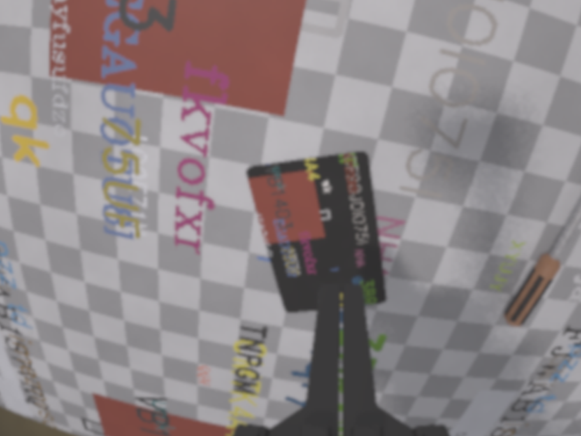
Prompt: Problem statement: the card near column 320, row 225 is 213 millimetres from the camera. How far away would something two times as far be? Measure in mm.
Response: 426 millimetres

